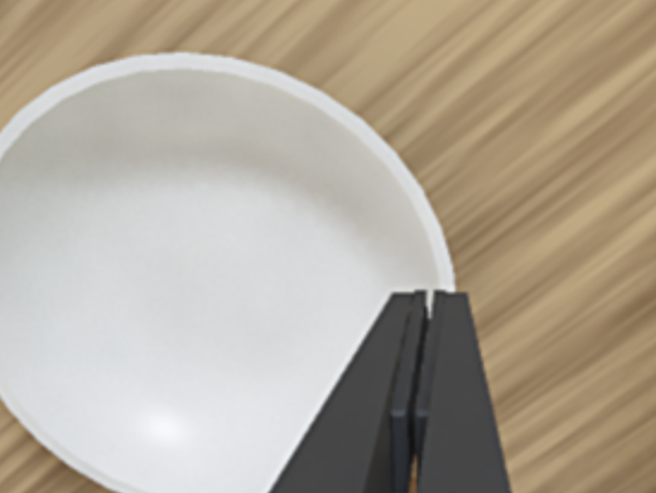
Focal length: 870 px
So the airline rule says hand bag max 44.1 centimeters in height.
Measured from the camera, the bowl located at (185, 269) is 21.7 centimeters away.
